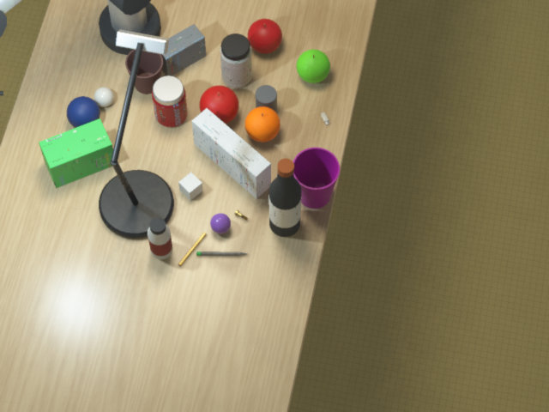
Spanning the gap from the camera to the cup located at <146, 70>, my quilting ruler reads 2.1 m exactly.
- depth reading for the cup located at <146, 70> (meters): 2.1
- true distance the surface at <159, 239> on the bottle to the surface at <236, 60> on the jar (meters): 0.29
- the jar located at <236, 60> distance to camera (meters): 2.03
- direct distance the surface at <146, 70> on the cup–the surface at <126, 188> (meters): 0.26
